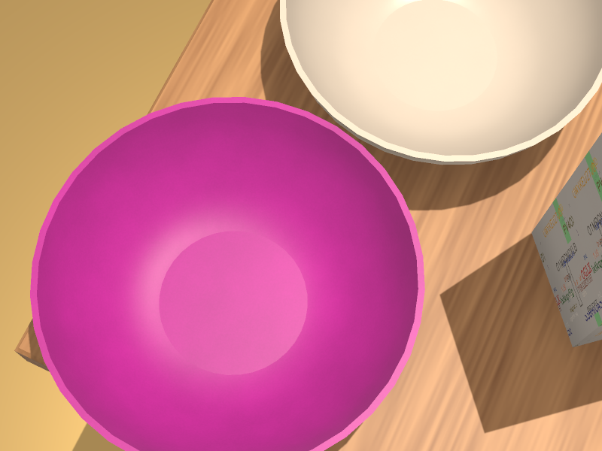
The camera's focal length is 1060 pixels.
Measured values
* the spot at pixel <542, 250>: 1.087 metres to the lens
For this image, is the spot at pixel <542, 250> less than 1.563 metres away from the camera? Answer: yes
